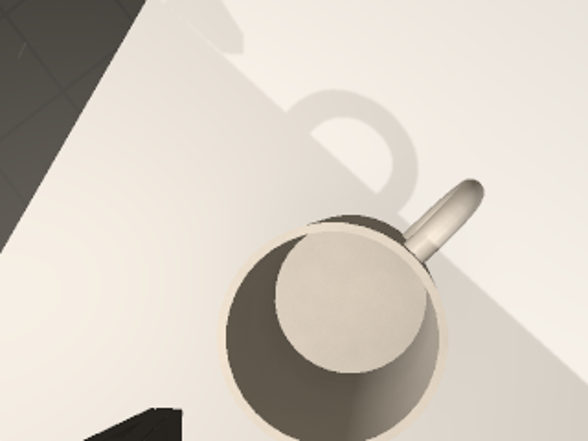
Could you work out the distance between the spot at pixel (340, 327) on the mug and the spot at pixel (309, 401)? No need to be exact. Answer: 6 centimeters
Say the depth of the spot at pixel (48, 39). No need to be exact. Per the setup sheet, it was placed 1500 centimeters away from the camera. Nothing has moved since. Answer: About 36 centimeters, going by the photo. Is 1500 centimeters a typo?
